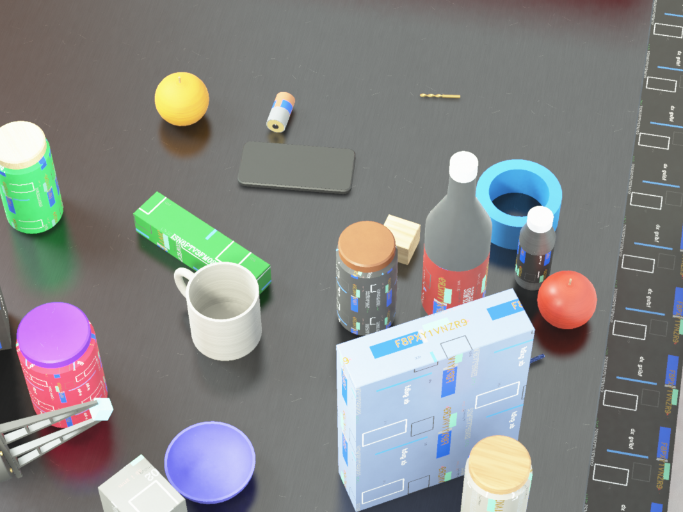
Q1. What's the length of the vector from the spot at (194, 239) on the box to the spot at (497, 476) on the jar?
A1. 0.53 metres.

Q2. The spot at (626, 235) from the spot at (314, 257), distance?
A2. 1.29 metres.

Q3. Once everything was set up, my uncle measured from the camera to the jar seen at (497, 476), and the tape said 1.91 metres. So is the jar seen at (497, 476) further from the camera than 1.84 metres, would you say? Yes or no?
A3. Yes.

